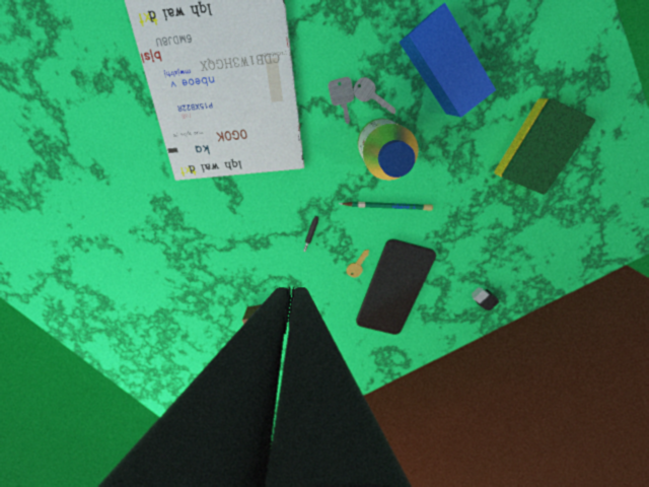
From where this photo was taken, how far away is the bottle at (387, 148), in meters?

0.28

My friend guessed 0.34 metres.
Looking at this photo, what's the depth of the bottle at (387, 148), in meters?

0.28

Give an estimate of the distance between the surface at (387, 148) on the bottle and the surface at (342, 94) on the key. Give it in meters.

0.12

